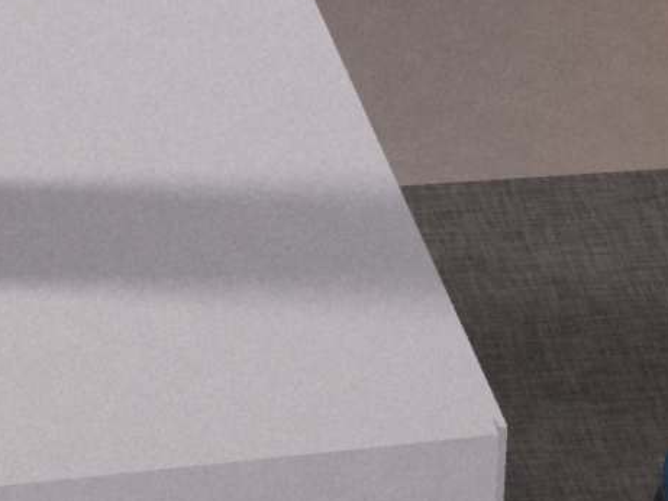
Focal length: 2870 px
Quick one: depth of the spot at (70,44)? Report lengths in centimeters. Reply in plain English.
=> The depth is 99 cm.
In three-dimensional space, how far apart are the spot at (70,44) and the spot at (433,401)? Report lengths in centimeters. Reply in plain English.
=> 24.8 cm
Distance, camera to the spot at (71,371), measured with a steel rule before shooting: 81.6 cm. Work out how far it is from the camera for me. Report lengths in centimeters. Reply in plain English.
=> 81.6 cm from the camera.
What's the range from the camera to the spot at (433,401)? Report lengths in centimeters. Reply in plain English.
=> That's 80.6 cm.
